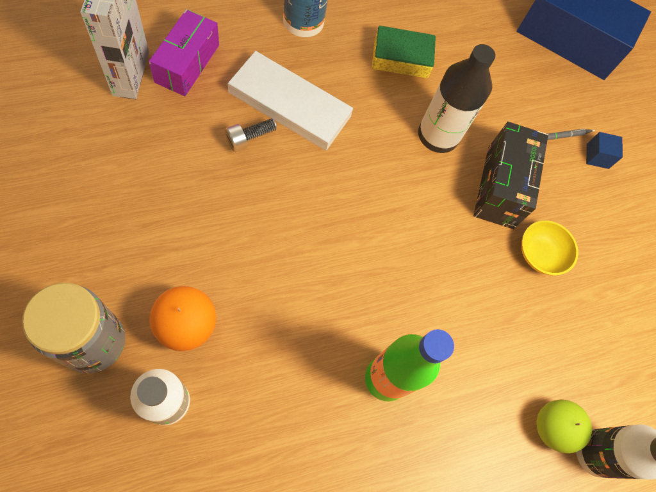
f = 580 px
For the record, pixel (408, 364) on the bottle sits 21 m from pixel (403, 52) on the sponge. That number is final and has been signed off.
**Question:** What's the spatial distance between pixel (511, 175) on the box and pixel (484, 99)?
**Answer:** 4.5 in

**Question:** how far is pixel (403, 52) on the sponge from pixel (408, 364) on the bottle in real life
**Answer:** That 21 m doesn't fit this picture. I'd estimate 21.1 in.

